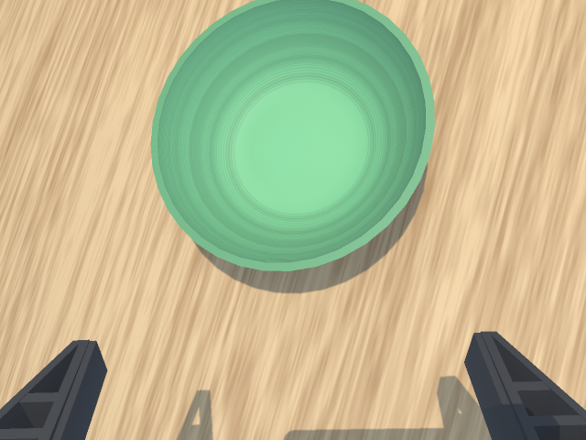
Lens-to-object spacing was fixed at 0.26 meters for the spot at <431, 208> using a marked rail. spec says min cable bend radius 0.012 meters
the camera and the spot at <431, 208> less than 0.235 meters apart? no
